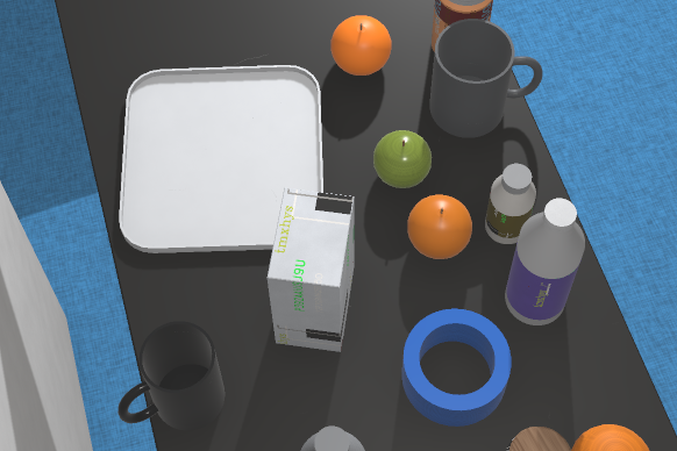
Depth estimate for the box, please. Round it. Relative to the camera, the box sits at a depth of 120 centimeters.
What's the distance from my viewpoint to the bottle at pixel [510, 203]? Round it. Measured from the camera, the bottle at pixel [510, 203] is 133 centimeters away.
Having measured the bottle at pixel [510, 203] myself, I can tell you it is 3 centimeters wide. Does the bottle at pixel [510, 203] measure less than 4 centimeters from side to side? Yep
